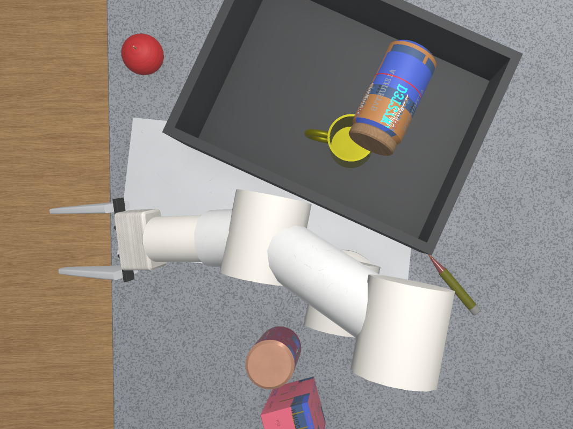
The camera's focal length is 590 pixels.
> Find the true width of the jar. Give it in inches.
2.7 inches
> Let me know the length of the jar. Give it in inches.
6.1 inches
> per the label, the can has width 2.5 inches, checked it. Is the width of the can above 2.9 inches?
no
